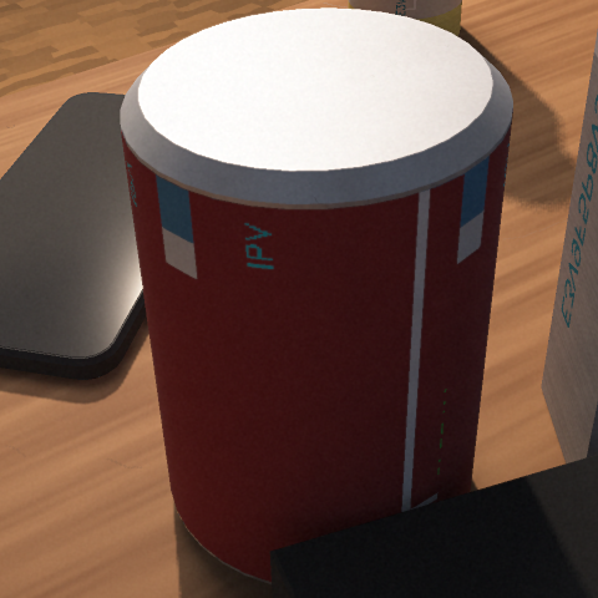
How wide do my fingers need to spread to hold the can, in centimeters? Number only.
7
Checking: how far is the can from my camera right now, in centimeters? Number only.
18.4
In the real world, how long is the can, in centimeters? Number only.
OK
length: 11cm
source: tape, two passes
11
